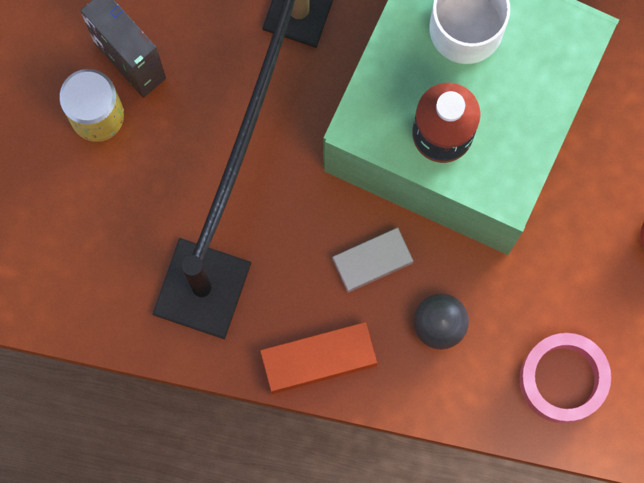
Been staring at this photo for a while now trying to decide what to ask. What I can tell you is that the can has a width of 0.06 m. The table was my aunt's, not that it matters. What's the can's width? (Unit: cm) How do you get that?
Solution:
Physical size = 6.0 cm (from the question)
There's nothing to calculate: the width is 6.0 cm.
